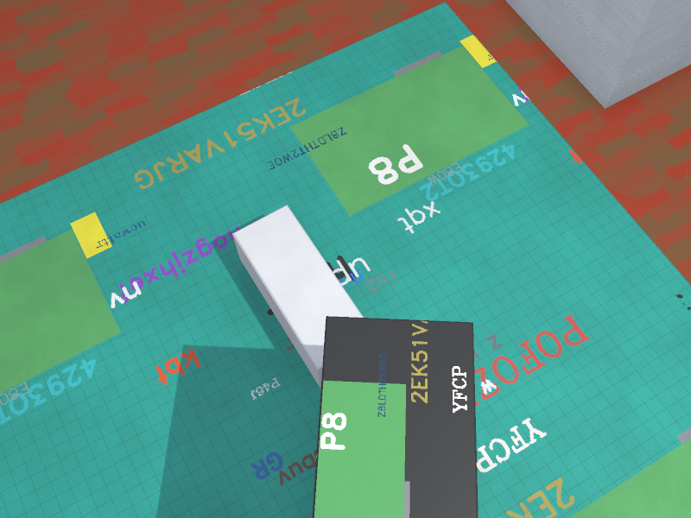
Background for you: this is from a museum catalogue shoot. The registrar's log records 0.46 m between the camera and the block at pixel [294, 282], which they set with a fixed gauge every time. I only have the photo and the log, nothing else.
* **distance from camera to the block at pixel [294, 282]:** 0.46 m.
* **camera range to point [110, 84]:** 1.463 m.
